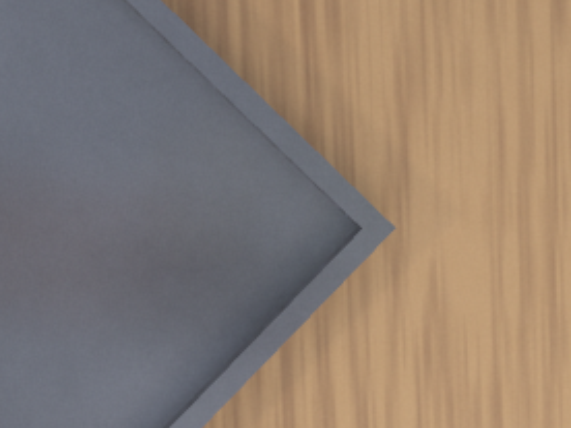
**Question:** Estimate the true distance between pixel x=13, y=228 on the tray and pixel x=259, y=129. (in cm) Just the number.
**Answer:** 8.3

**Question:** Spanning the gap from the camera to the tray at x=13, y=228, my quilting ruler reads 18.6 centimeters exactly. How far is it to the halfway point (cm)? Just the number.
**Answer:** 9.3

